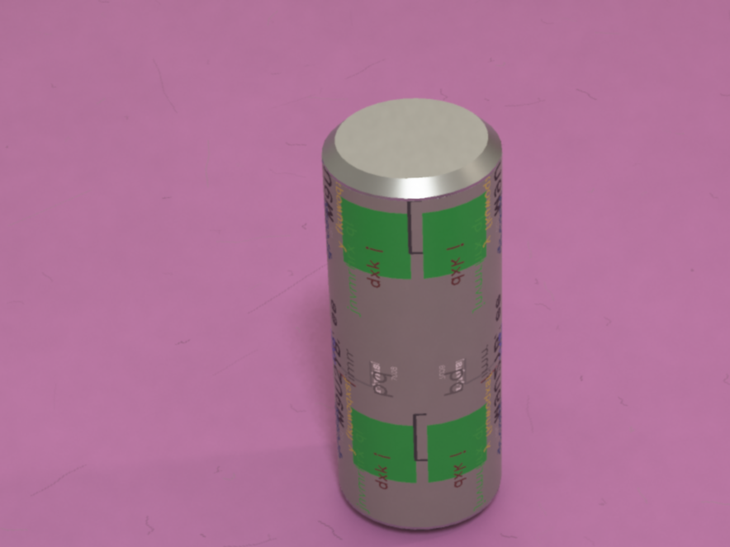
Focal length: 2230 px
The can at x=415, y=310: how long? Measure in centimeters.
13.9 centimeters.
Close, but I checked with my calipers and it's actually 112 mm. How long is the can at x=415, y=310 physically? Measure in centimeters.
11.2 centimeters.
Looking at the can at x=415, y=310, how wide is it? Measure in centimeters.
4.2 centimeters.
